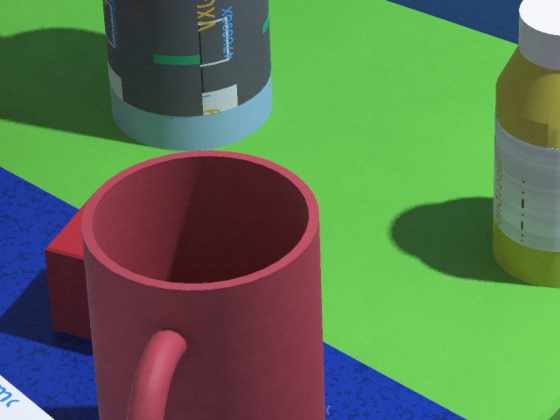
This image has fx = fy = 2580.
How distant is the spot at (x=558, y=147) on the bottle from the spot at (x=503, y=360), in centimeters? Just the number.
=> 7
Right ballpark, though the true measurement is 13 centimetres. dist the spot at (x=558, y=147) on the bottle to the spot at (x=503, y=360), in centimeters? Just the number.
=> 13
